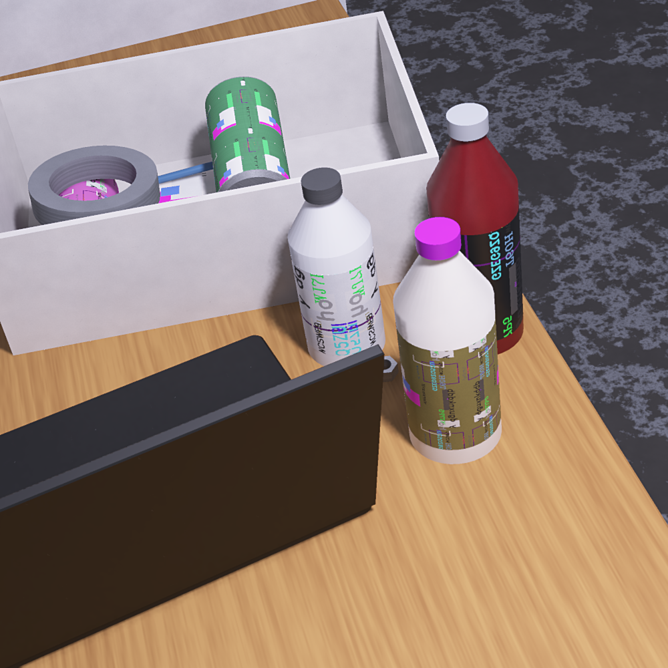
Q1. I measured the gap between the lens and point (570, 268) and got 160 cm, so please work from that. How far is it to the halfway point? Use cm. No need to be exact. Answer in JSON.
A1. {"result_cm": 80}

